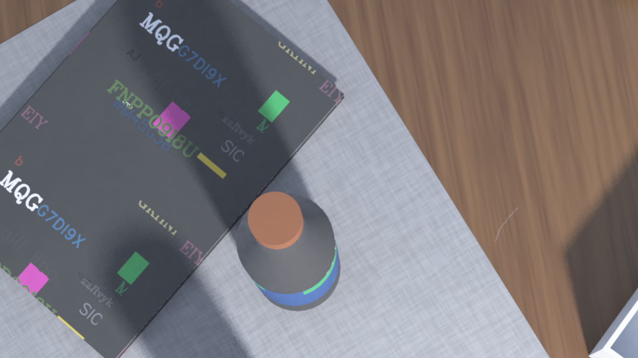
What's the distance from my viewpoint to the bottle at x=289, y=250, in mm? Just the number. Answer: 891
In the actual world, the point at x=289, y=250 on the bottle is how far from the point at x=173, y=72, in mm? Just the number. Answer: 258
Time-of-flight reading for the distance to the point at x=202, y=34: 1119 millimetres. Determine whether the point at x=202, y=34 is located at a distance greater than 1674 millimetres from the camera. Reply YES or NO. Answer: NO
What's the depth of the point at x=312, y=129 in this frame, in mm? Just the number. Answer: 1104
